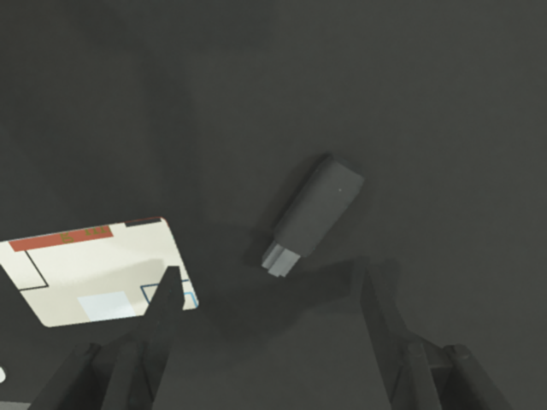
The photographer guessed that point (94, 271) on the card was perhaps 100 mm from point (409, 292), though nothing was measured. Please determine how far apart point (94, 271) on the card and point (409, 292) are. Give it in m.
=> ~0.152 m
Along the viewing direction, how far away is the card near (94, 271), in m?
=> ~0.166 m
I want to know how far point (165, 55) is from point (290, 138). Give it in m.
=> ~0.053 m
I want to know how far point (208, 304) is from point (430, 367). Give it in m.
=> ~0.105 m
